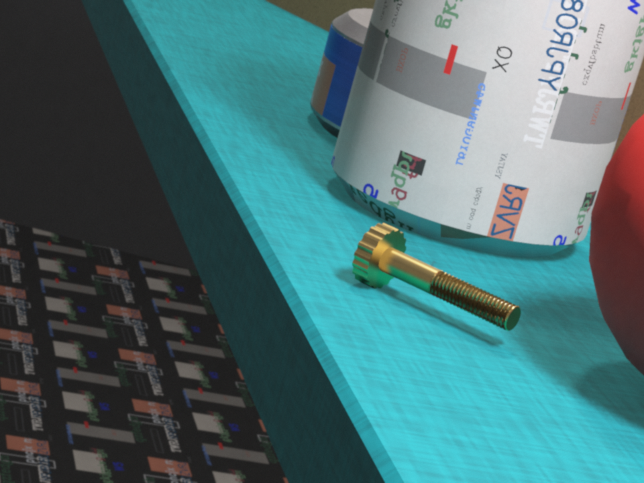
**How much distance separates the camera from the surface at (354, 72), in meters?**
That's 0.522 m.

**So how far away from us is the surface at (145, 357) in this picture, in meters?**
2.881 m.

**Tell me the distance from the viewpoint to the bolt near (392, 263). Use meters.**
Depth: 0.388 m.

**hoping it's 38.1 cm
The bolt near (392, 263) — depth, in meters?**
About 0.388 m.

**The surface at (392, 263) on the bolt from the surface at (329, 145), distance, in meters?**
My estimate is 0.139 m.

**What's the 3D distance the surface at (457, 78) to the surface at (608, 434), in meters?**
~0.122 m

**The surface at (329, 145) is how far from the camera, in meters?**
Somewhere near 0.522 m.

